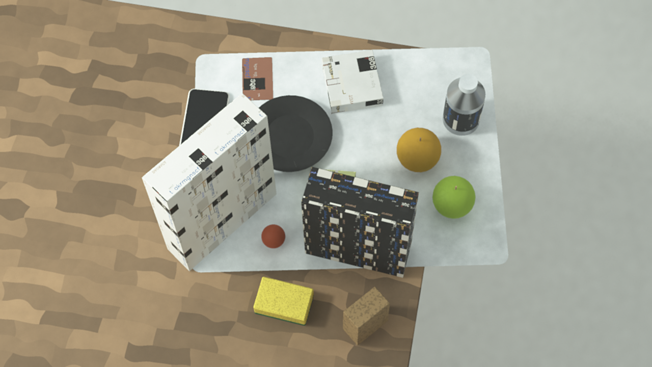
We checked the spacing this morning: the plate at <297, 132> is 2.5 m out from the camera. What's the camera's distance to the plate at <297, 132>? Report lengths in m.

2.5

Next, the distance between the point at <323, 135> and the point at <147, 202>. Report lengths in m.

0.39

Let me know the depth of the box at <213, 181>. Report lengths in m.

2.16

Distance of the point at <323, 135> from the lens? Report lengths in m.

2.49

